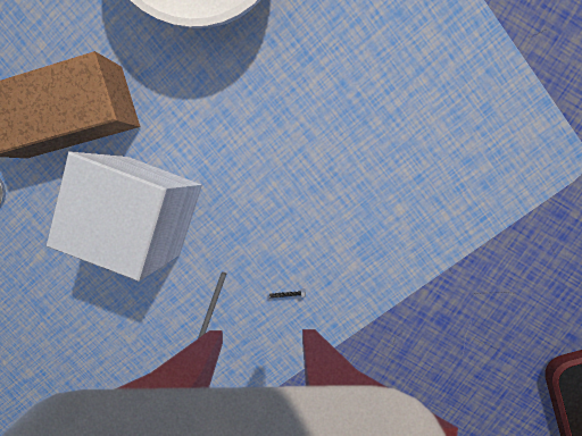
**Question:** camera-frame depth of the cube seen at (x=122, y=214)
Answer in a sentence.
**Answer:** Its depth is about 11.8 centimetres.

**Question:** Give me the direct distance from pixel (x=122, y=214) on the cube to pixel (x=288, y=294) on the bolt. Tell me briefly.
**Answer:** Approximately 9 centimetres.

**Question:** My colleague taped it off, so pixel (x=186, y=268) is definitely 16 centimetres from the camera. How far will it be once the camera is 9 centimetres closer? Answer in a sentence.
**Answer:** That would be 7 centimetres.

